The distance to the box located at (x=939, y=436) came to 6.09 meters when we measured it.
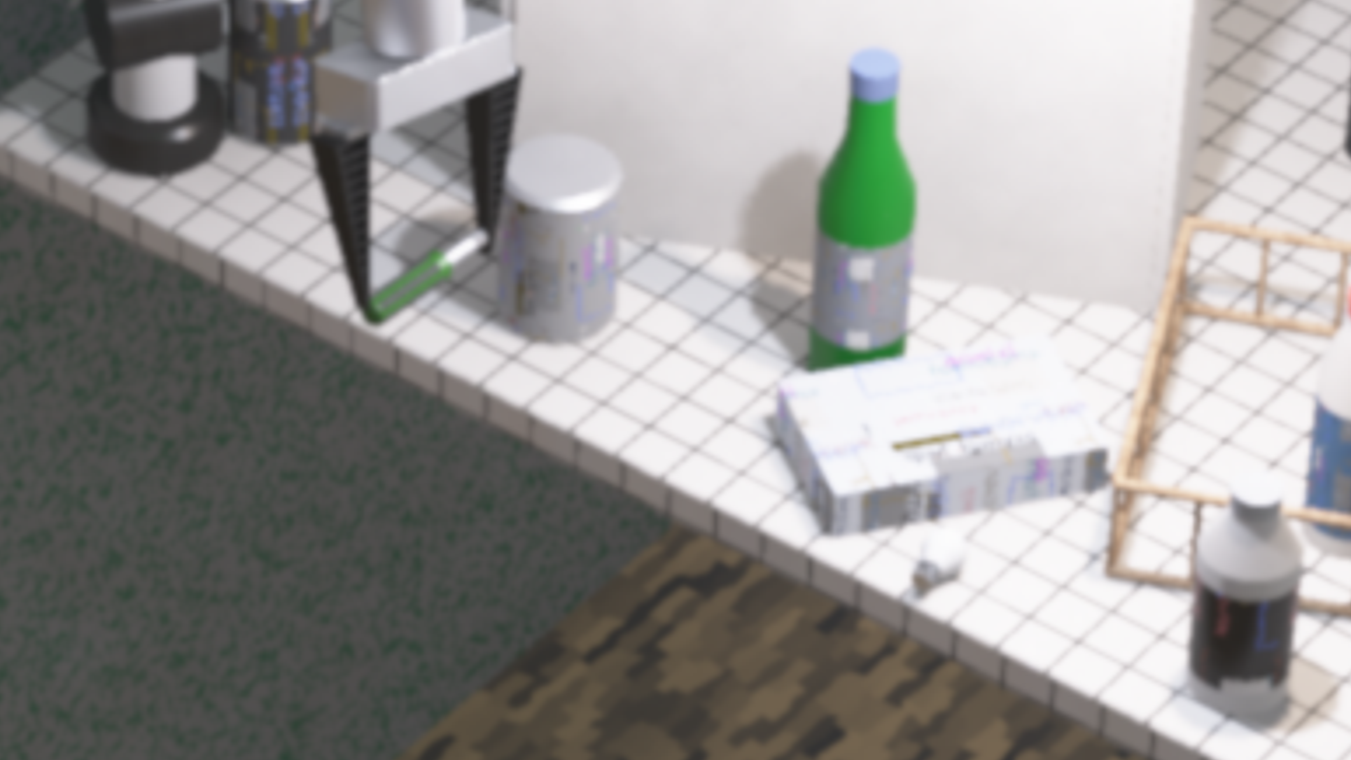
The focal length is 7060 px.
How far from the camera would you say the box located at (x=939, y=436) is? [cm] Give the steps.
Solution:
Distance = 609.0 cm (from the question)
No estimate is needed, so the answer is 609.0 cm.
